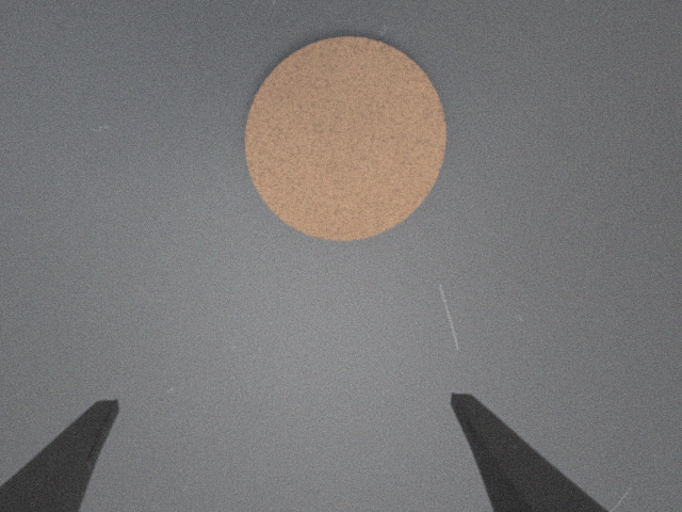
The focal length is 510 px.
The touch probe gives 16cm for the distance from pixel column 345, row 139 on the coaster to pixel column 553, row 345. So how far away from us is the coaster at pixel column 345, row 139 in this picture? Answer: Approximately 22.5cm
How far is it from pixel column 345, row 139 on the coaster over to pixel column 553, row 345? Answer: 16cm
